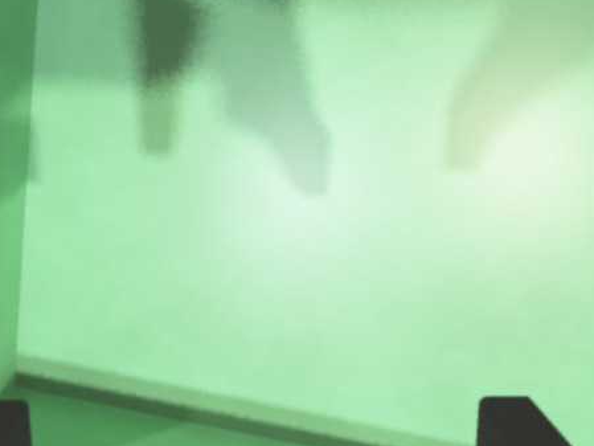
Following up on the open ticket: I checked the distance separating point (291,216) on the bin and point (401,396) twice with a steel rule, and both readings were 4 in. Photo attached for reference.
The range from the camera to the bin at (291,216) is 11.6 in.
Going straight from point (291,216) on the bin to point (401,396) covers 4 in.
